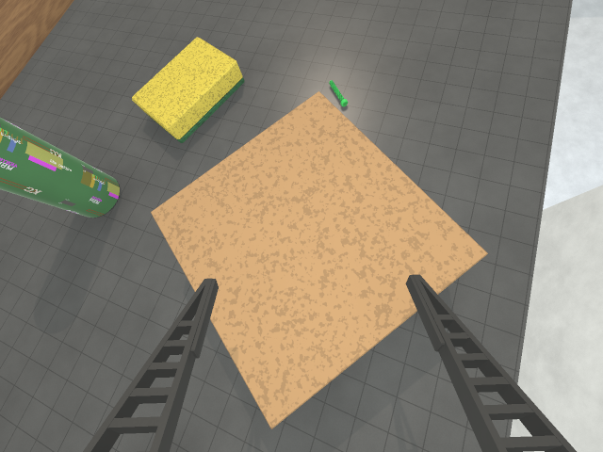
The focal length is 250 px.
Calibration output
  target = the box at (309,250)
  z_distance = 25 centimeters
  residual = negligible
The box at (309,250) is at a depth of 25 centimeters.
